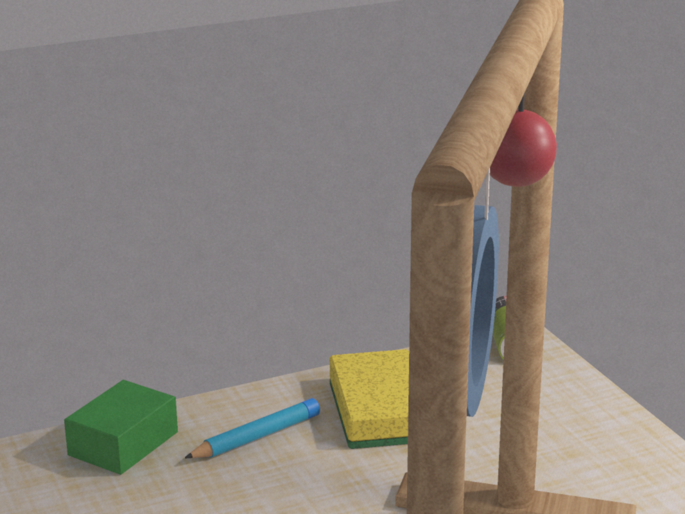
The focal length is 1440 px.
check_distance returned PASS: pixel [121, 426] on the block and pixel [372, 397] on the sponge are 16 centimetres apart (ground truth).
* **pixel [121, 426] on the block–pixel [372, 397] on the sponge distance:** 16 centimetres.
